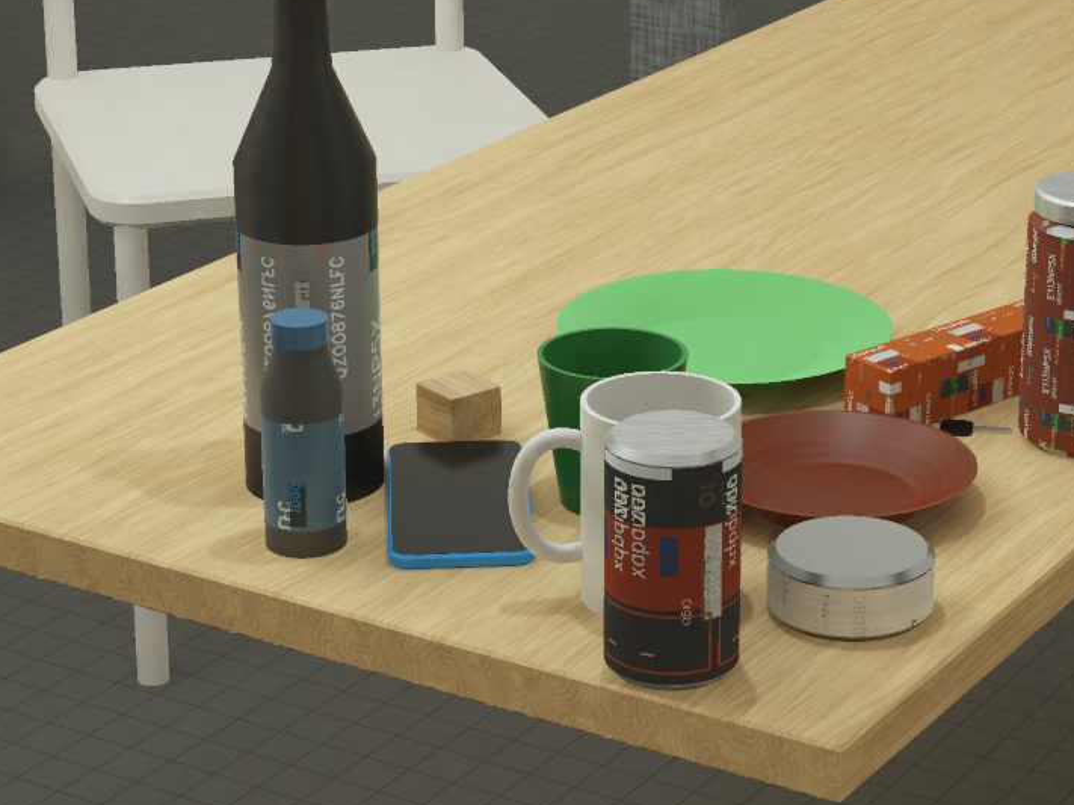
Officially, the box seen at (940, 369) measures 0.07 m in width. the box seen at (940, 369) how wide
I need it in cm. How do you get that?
Real size = 7.0 cm (given)
There's nothing to calculate: the width is 7.0 cm.
